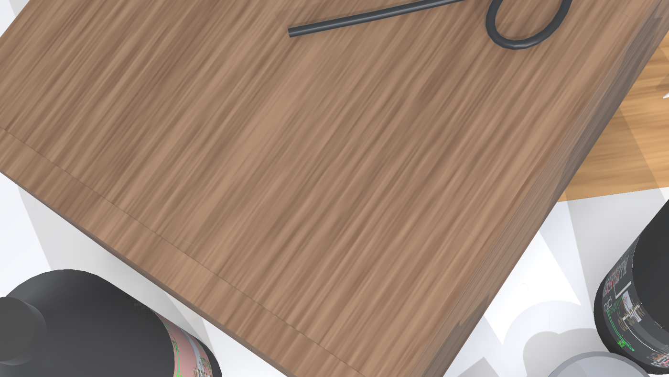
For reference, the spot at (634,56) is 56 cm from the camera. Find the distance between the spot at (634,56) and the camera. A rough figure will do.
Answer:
56 cm
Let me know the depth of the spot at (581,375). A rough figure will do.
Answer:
65 cm
